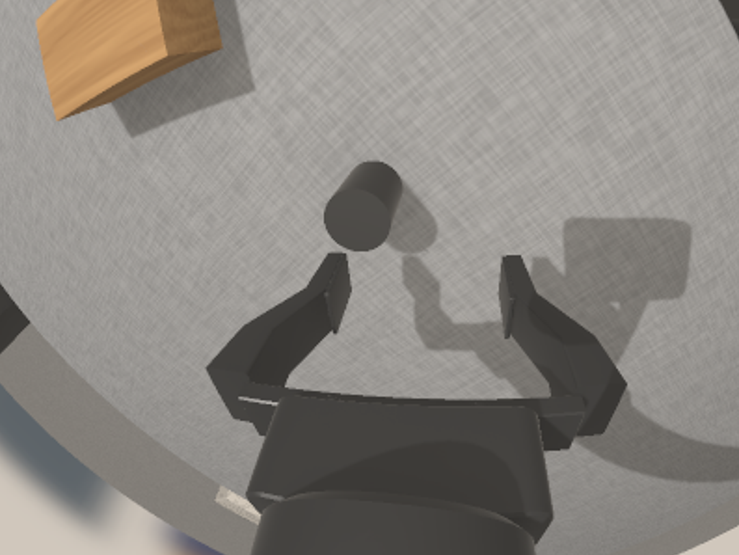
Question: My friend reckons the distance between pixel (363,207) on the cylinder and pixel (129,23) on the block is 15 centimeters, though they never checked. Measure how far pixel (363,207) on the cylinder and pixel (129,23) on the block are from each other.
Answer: Looks like 13 centimeters.

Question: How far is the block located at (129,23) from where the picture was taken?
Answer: 12 centimeters, roughly.

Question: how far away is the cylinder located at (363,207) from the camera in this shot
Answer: Somewhere near 15 centimeters.

